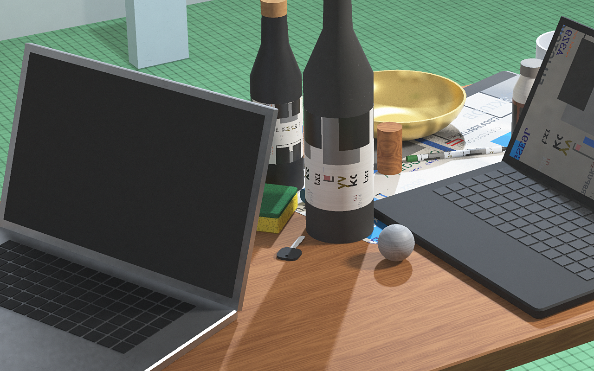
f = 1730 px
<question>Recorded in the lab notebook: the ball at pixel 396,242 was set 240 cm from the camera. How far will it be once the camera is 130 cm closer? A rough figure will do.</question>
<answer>110 cm</answer>
